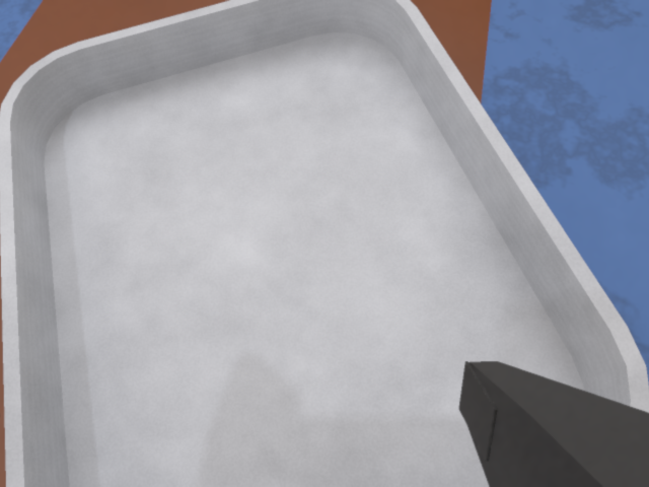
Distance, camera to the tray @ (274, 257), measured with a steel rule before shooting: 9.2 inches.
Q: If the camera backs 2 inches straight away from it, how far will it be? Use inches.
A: 11.2 inches.
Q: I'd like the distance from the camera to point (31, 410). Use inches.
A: 7 inches.
